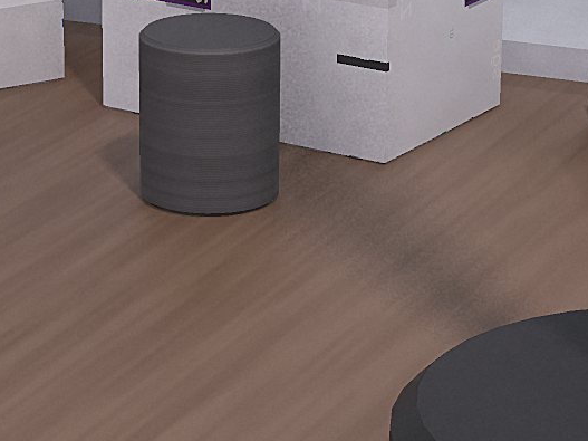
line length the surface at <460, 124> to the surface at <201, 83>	11 cm.
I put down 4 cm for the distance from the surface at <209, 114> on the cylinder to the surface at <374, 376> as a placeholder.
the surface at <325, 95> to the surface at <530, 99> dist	8 cm.
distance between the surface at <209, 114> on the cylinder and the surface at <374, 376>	11 cm.
